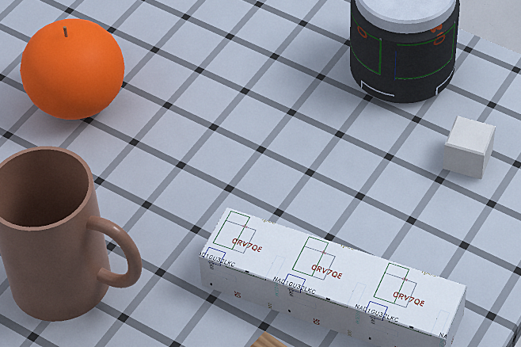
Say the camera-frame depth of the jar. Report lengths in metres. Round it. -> 1.15 m.
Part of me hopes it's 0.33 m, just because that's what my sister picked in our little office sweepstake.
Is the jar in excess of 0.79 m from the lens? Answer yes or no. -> Yes.
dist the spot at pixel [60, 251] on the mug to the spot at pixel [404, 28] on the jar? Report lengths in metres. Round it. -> 0.32 m.
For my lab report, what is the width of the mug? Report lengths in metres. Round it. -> 0.08 m.
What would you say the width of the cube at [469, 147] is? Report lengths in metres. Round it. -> 0.04 m.
